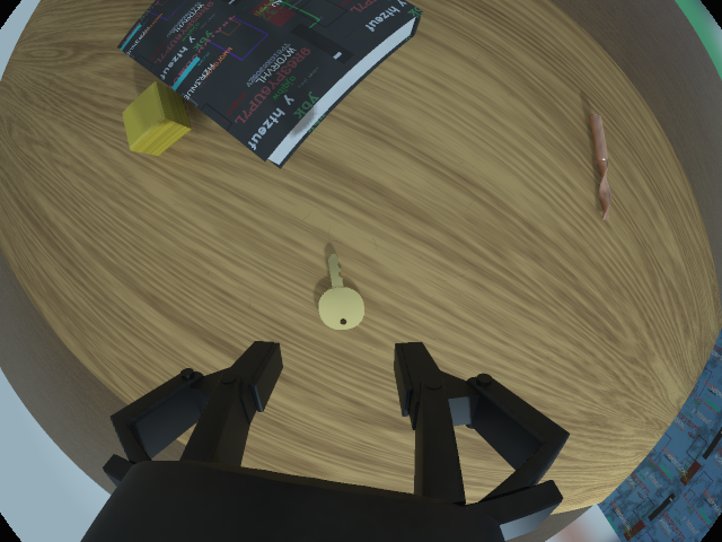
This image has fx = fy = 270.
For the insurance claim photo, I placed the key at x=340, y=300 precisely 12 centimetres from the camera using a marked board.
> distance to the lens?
12 centimetres.
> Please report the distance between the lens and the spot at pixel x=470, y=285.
12.2 centimetres.
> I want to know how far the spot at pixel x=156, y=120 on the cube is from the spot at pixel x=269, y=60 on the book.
5.5 centimetres.
